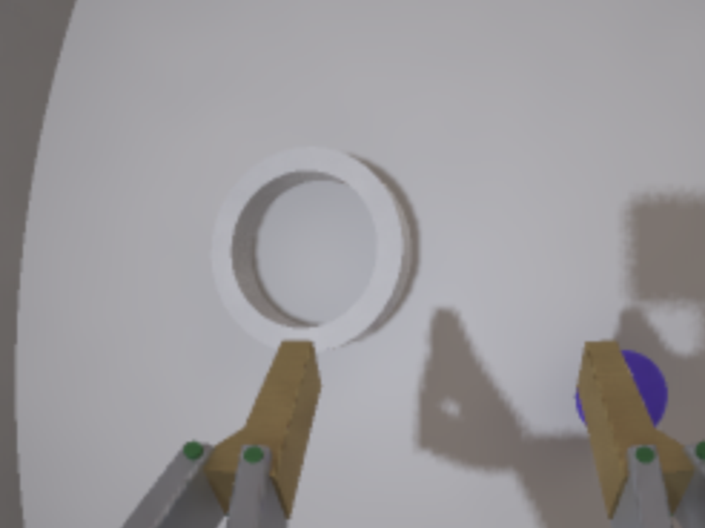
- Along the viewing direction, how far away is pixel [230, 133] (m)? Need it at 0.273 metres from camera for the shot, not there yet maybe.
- 0.313 metres
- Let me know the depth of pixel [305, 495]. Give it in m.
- 0.287 metres
